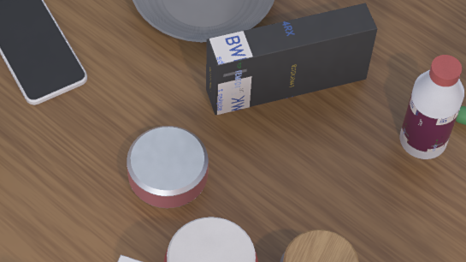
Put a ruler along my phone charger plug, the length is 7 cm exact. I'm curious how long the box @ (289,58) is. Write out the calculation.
Depth ≈ 121.4 cm
Edge pixels: (206, 78), (375, 38)
Size in the image = √((375 - 206)² + (78 - 38)²) = 174 px
Focal length ≈ 1140 px
True size = depth × size in the image / focal length = 121.4 × 174 / 1140 = 18.5 cm
